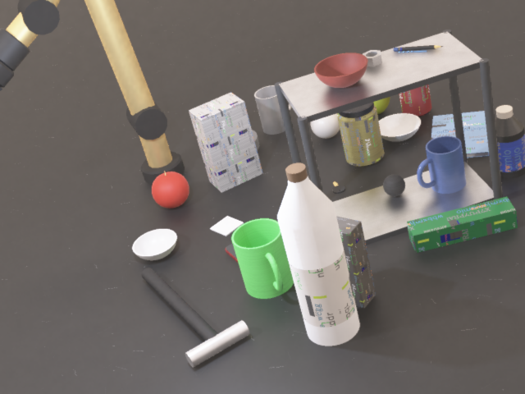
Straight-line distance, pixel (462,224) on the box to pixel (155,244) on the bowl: 61 centimeters.
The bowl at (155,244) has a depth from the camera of 185 centimeters.
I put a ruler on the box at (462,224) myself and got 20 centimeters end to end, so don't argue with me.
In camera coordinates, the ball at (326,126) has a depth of 213 centimeters.
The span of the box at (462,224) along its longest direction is 20 centimeters.
